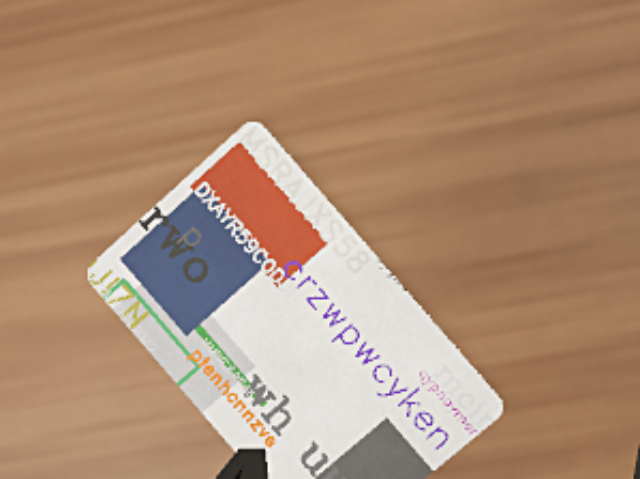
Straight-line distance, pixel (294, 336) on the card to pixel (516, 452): 2.2 inches.
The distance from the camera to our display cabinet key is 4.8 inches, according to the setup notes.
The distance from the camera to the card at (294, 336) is 7.5 inches.
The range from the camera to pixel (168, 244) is 7.6 inches.
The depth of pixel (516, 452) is 7.2 inches.
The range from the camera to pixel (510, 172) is 7.1 inches.
